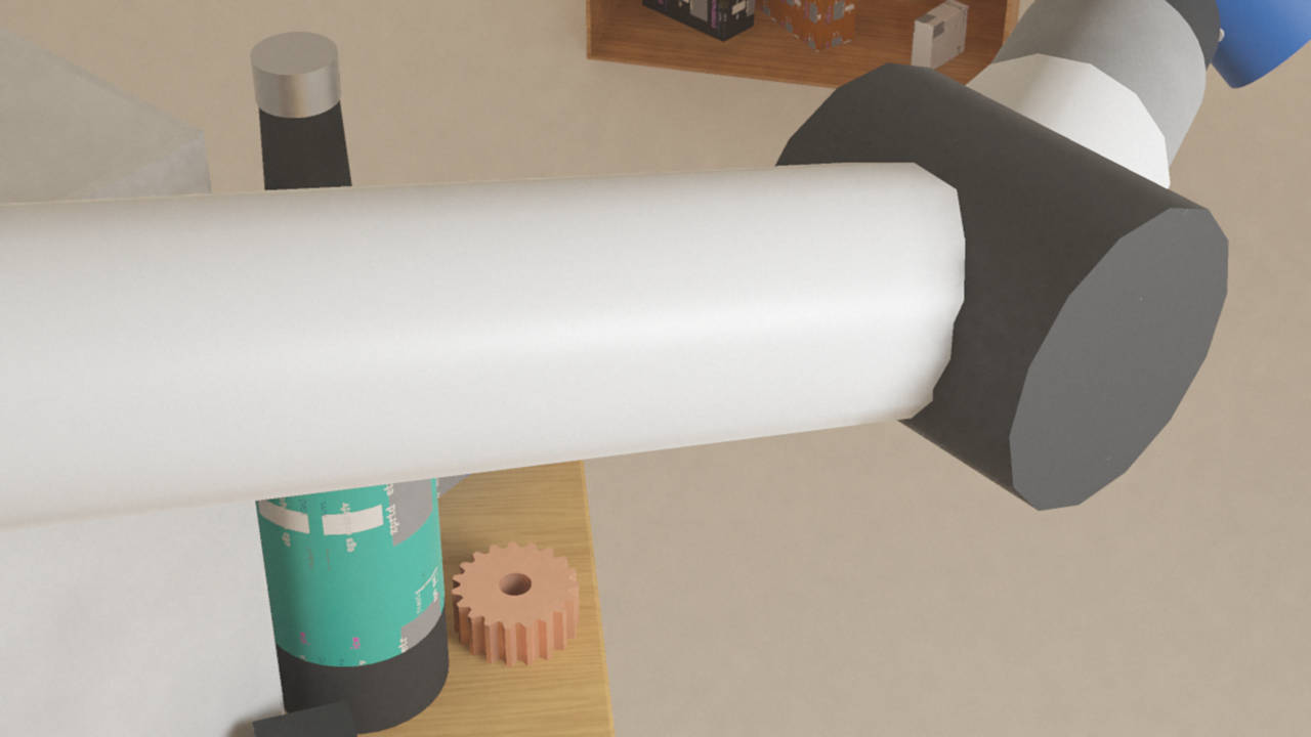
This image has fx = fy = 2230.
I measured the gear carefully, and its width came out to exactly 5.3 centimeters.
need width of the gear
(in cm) For the gear, the width is 5.3 centimeters.
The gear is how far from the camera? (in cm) The camera sees the gear at a depth of 94.6 centimeters.
